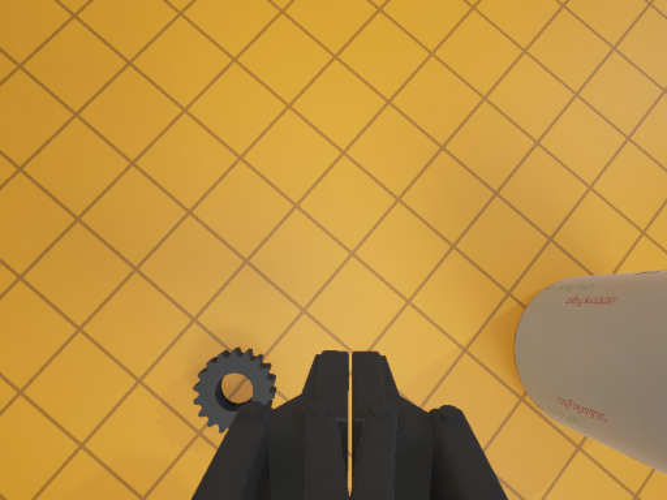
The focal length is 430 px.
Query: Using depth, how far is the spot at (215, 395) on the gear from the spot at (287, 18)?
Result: It's about 16.9 cm.
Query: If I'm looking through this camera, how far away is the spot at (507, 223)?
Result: It's 19.6 cm away.
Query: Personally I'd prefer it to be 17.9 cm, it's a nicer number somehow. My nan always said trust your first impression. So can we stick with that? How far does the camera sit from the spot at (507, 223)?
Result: 19.6 cm, roughly.
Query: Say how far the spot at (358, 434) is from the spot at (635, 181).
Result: 19.2 cm or so.
